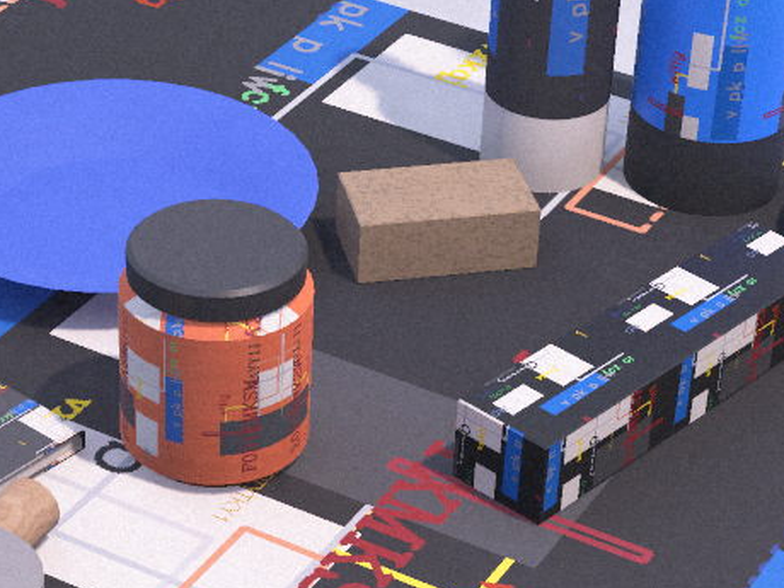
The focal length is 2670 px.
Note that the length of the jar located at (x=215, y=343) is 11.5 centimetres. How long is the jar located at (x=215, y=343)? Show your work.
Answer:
Real span ≈ 11.5 cm (given)
No estimate is needed, so the answer is 11.5 cm.
